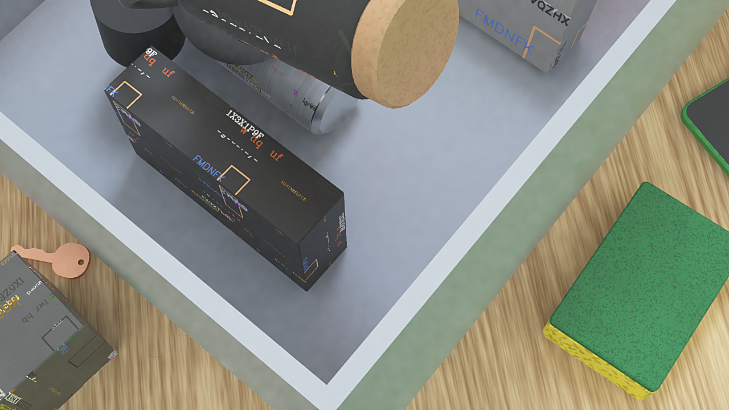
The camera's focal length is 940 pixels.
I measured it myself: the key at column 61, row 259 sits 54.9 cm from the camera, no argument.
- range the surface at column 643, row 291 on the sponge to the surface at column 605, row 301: 2.1 cm.
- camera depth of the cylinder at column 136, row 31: 51.4 cm.
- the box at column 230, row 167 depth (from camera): 48.3 cm.
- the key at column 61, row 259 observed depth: 54.9 cm.
